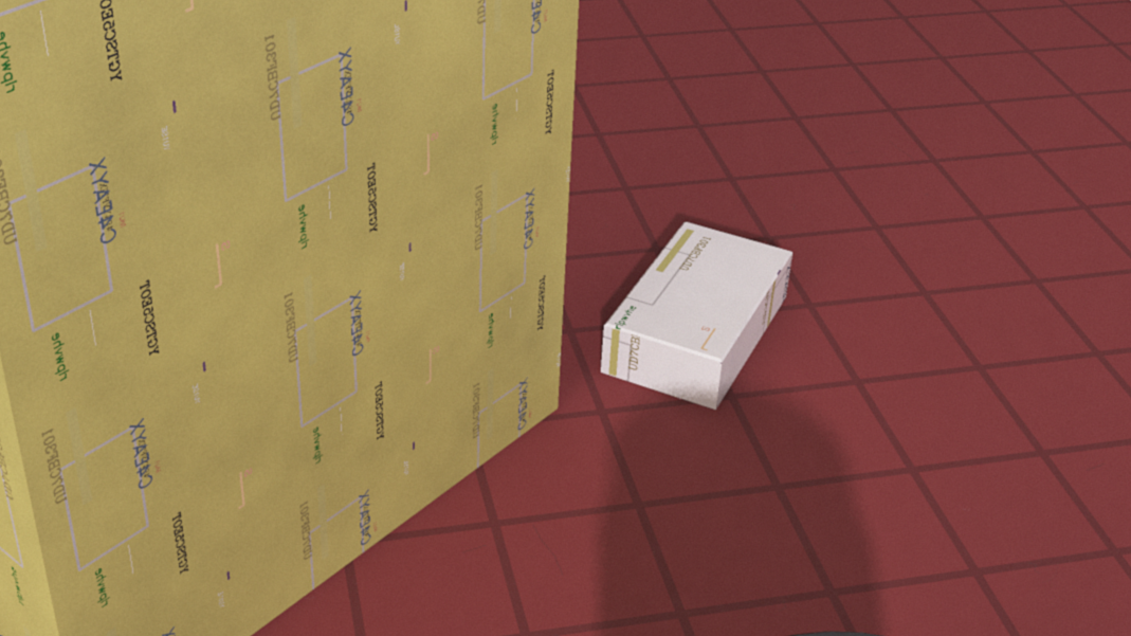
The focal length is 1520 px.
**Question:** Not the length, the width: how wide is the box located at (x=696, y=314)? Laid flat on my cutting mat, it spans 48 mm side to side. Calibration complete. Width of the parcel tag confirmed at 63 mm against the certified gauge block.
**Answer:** 48 mm

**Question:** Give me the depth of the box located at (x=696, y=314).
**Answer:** 545 mm.

